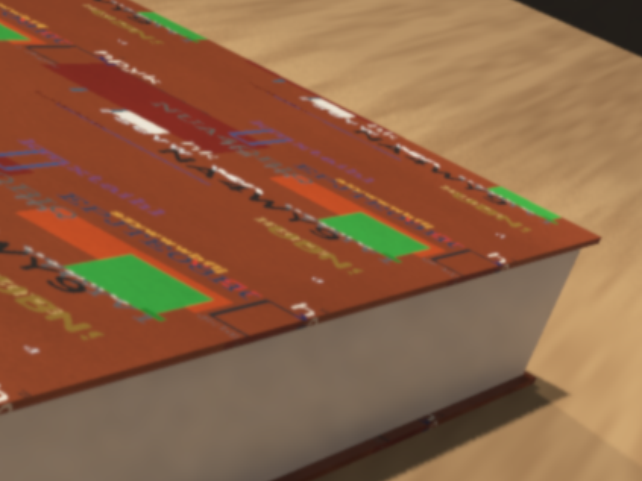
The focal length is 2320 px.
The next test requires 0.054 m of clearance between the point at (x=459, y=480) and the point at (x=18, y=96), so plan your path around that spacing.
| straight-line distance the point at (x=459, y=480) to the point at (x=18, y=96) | 0.07 m |
